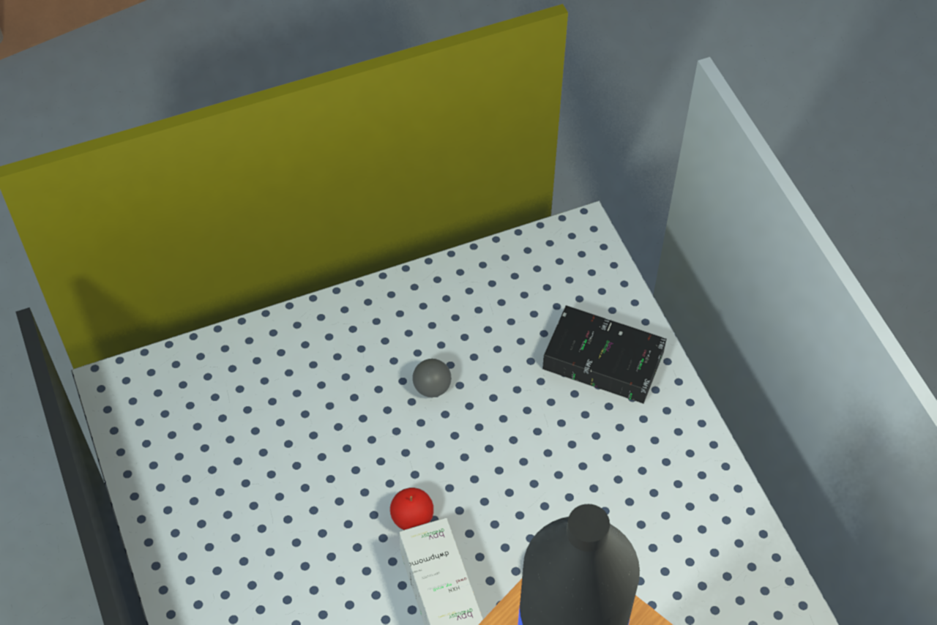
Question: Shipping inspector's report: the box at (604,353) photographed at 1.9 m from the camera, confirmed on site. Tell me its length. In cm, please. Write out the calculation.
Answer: Depth = 190.0 cm (as stated)
Edge pixels: (552, 336), (656, 371)
Size in pixels = √((656 - 552)² + (371 - 336)²) = 110 px
Focal length ≈ 1510 px
Physical size = depth · size in pixels / focal length = 190.0 · 110 / 1510 = 13.8 cm
